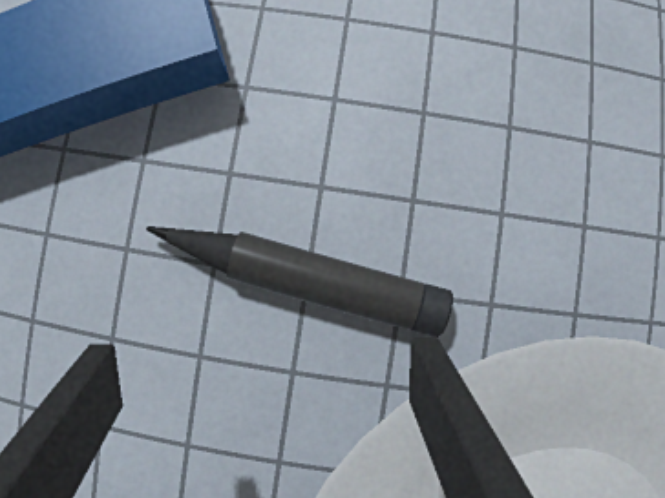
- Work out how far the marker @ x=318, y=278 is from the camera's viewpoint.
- About 216 mm from the camera.
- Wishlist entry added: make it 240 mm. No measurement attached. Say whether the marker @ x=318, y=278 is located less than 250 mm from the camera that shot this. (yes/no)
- Yes
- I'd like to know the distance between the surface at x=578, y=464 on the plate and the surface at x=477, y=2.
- That's roughly 194 mm.
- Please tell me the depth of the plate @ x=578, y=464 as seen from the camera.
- Depth: 226 mm.
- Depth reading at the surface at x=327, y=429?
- The surface at x=327, y=429 sits about 230 mm away.
